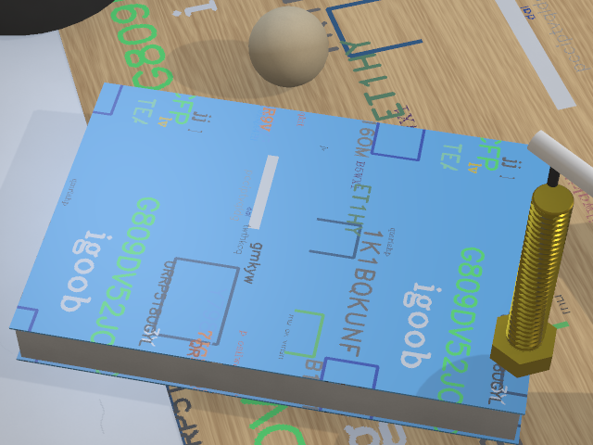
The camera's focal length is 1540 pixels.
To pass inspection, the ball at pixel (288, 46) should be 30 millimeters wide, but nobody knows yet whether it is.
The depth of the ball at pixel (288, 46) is 795 millimeters.
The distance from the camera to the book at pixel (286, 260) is 719 millimeters.
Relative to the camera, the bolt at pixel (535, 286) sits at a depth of 447 millimeters.
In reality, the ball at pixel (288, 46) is 42 millimeters wide.
